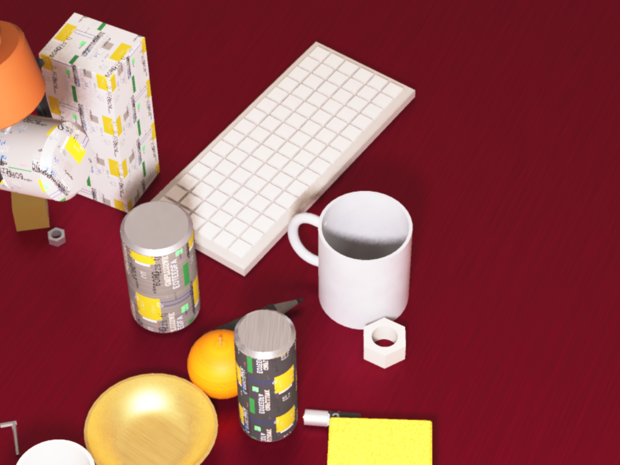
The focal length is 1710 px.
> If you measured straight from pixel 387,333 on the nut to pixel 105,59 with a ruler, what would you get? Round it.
About 0.4 meters.
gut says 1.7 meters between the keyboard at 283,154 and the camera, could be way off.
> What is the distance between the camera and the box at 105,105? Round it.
About 1.6 meters.
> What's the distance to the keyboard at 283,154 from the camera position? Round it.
About 1.8 meters.
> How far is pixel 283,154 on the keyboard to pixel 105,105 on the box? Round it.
About 0.2 meters.
